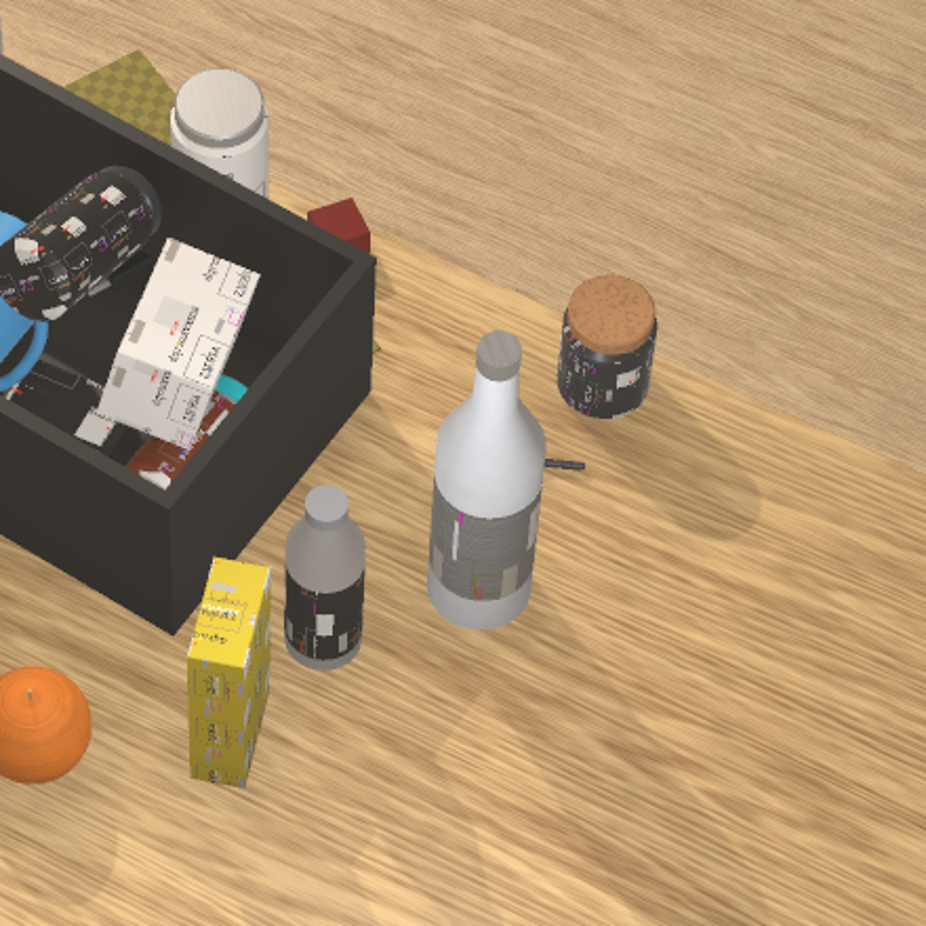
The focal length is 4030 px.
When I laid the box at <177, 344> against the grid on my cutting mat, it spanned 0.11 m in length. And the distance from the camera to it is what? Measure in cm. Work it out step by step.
Real span = 11.0 cm, as given
Edge pixels: (141, 431), (214, 256)
Span in the image = sqrt((214 - 141)**2 + (431 - 256)**2) = 190 px
Depth = focal length * real span / span in the image = 4030 * 11.0 / 190 = 233.3 cm
